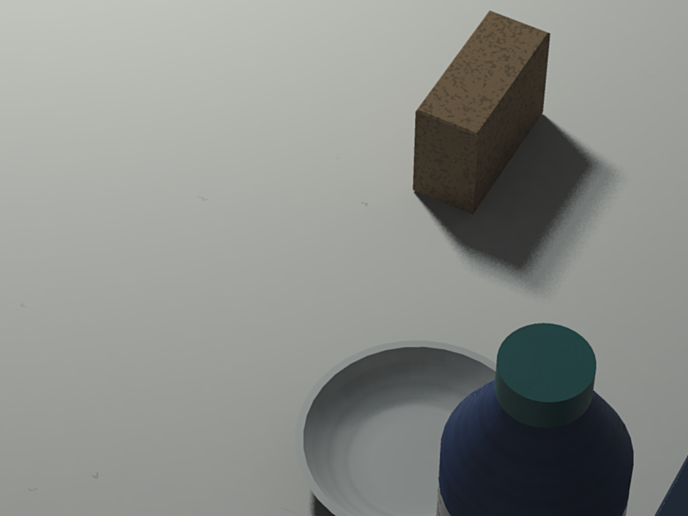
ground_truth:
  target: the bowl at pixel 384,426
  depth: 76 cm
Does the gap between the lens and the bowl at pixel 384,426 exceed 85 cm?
no

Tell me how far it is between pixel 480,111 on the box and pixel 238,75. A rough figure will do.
11 cm

